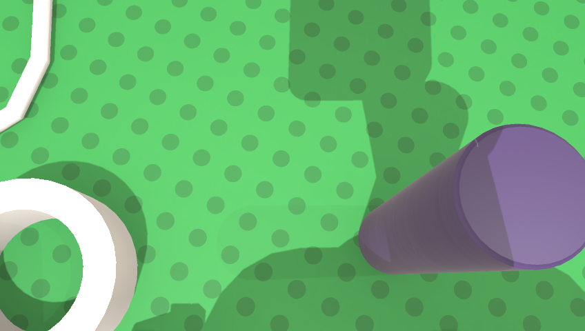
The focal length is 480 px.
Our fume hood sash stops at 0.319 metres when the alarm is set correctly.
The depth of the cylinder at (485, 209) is 0.065 metres.
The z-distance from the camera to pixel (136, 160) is 0.145 metres.
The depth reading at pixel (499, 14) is 0.16 metres.
